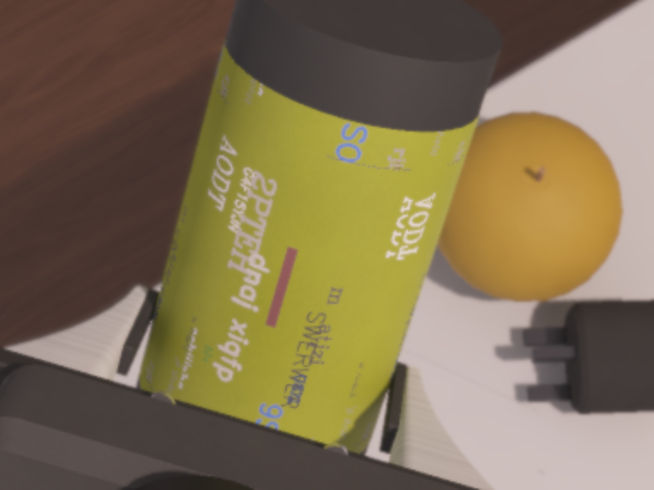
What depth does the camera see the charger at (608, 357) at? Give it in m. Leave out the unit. 0.627
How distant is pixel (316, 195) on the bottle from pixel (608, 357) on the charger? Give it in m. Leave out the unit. 0.313
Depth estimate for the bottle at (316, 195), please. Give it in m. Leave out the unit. 0.336
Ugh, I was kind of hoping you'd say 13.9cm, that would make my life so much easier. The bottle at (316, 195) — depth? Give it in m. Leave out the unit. 0.336
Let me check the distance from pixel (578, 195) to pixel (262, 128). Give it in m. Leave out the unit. 0.299
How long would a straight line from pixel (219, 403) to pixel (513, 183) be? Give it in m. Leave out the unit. 0.277
